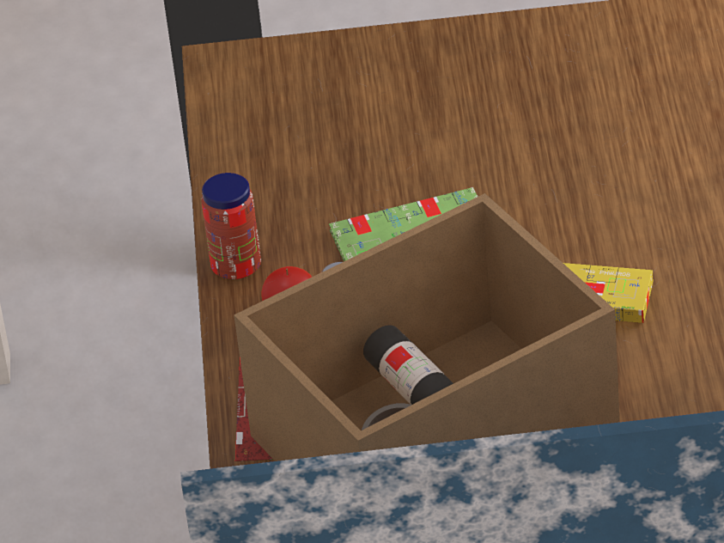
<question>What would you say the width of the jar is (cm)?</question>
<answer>7 cm</answer>
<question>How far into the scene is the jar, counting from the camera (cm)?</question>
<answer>495 cm</answer>
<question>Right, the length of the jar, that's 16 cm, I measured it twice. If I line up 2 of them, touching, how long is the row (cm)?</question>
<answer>32 cm</answer>
